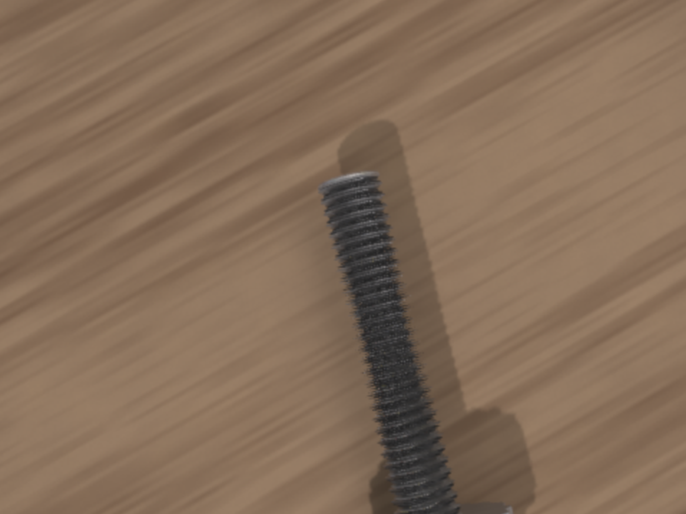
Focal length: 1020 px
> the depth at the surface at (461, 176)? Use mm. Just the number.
267
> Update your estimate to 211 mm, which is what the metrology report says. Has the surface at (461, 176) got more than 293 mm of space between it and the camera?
No.
